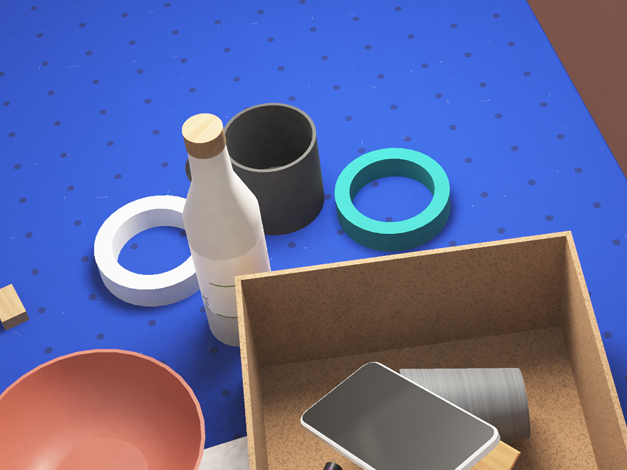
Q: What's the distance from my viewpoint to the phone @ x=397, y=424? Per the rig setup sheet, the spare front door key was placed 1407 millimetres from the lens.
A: Depth: 1009 millimetres.
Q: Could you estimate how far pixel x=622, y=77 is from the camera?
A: The camera is 2670 millimetres from pixel x=622, y=77.
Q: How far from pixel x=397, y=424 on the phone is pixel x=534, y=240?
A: I'd say 187 millimetres.
